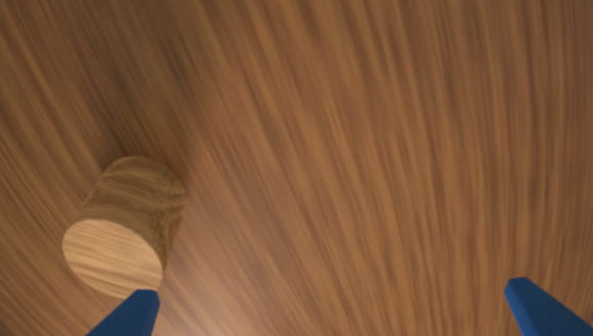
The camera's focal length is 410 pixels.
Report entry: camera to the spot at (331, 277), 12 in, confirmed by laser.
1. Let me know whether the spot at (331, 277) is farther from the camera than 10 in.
Yes.
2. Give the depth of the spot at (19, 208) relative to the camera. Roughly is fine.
11 in.
